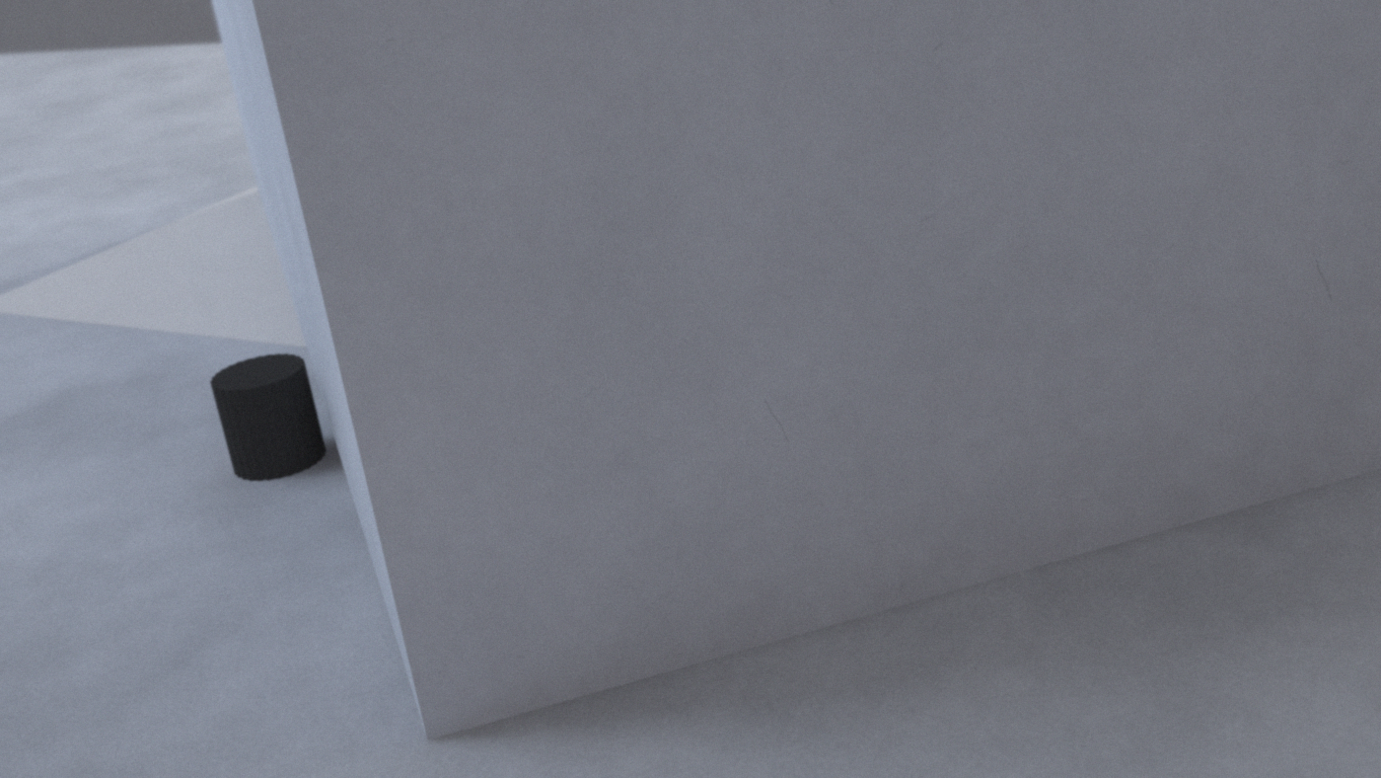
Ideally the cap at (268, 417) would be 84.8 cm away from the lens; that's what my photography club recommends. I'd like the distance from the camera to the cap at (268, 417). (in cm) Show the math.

Physical size: about 2.1 cm
Edge pixels: (222, 428), (314, 405)
Apparent size = sqrt((314 - 222)^2 + (428 - 405)^2) = 95 px
Focal length: about 1830 px
Distance from the camera = focal length * physical size / apparent size = 1830 * 2.1 / 95 = 40.5 cm
